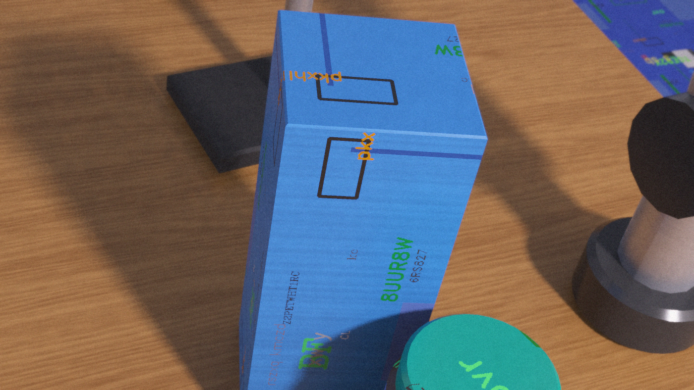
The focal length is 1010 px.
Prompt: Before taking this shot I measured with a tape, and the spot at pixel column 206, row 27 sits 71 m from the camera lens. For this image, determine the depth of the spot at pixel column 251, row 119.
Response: 62 cm

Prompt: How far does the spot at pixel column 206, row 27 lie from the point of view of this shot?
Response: That 71 m doesn't fit this picture. I'd estimate 71 cm.

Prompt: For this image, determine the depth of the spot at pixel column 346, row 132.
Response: 35 cm

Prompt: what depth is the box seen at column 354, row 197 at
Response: 37 cm

